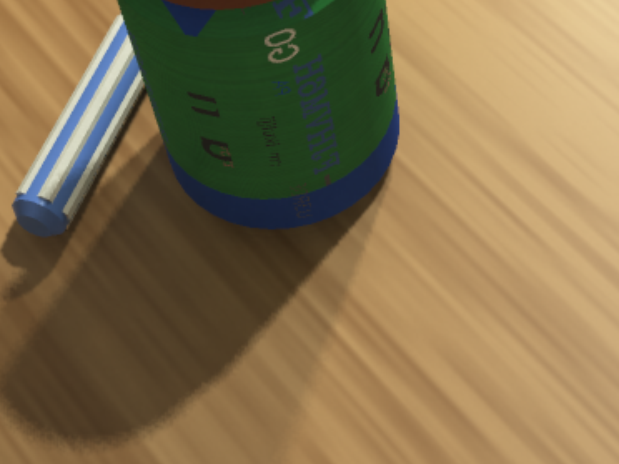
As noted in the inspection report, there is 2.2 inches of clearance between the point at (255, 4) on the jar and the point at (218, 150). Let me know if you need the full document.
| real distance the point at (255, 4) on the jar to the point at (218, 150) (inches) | 2.2 |
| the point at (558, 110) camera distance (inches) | 17.4 |
